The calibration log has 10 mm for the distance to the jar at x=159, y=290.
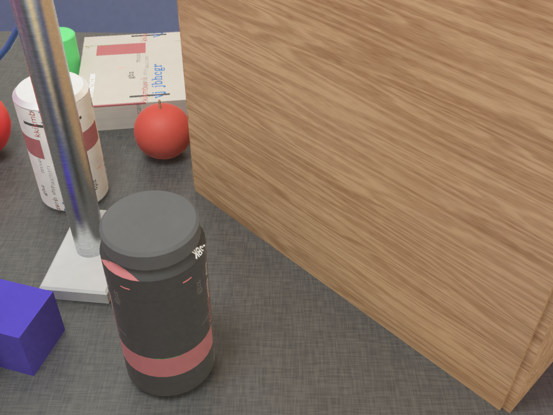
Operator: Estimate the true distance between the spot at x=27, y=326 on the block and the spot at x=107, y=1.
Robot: 2771 mm
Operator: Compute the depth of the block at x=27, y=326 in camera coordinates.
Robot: 467 mm
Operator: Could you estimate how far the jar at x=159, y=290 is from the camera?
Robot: That 10 mm doesn't fit this picture. I'd estimate 397 mm.
